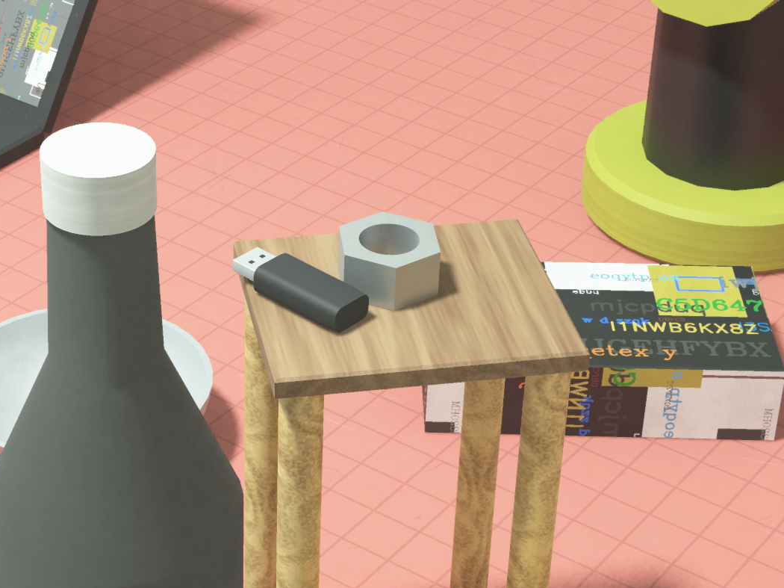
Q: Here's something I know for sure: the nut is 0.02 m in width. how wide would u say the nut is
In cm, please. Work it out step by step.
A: Actual span = 2.0 cm (your figure)
No estimate is needed, so the answer is 2.0 cm.
